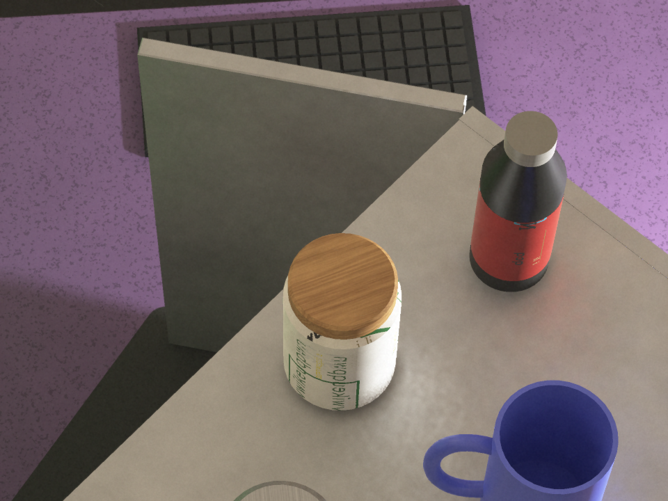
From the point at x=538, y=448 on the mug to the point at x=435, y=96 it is 0.3 m.
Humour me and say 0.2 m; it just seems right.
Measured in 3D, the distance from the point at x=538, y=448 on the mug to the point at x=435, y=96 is 0.3 m.
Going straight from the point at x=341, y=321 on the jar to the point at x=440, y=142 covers 0.2 m.
